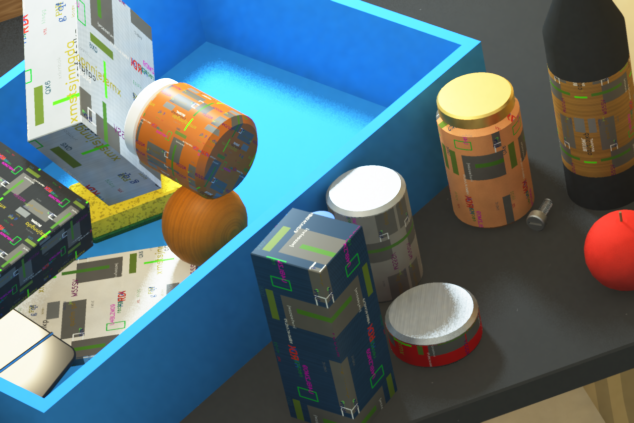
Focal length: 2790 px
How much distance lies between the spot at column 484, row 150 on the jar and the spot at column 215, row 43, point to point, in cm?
48
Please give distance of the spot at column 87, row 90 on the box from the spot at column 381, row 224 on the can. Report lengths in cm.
31
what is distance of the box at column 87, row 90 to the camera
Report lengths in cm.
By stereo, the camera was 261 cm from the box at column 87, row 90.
261
